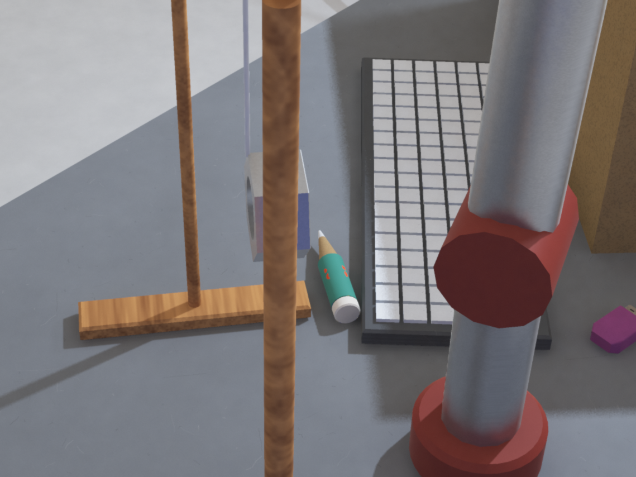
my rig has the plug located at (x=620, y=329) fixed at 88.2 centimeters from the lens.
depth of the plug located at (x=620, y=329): 88.2 centimeters
